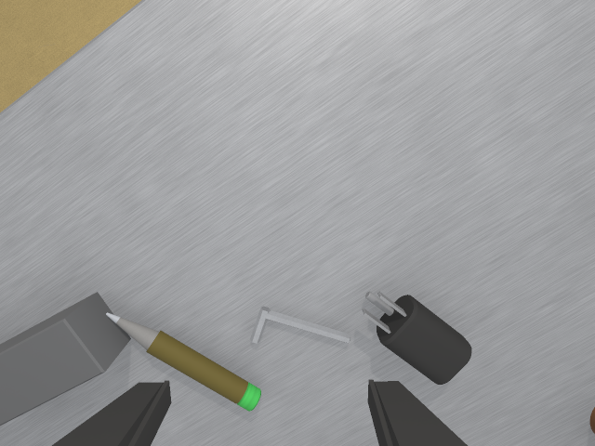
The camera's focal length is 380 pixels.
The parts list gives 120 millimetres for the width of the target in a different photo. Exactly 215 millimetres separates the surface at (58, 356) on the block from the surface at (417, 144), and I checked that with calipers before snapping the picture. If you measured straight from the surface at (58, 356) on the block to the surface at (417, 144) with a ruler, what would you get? The answer is 215 millimetres.
